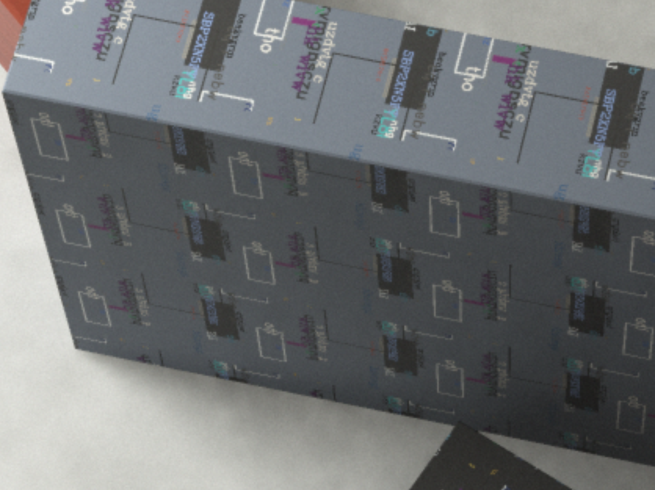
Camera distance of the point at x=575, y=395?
118.8 centimeters
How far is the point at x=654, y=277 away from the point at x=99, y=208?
19.6 centimeters
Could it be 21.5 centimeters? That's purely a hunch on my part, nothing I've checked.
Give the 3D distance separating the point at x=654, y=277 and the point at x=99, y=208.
19.6 centimeters
